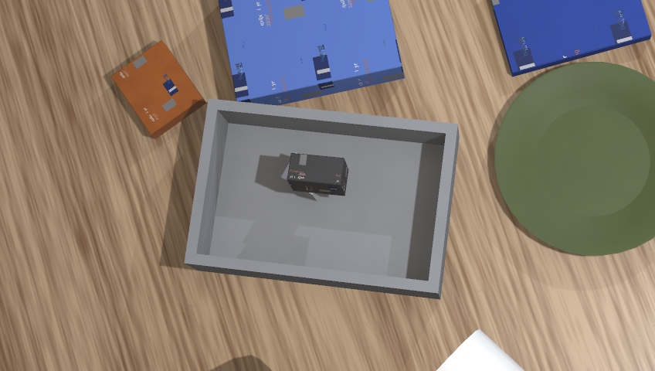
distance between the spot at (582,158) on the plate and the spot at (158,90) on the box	0.53 m
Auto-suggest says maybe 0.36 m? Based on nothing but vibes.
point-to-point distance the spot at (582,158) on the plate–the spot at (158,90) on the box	0.53 m
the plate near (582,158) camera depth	1.66 m
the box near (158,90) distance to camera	1.71 m
